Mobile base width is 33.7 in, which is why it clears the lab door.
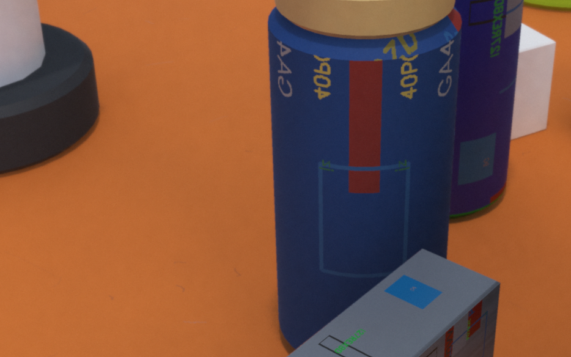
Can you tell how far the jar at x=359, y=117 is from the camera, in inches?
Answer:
Approx. 13.2 in
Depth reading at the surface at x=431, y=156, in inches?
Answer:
Approx. 13.8 in
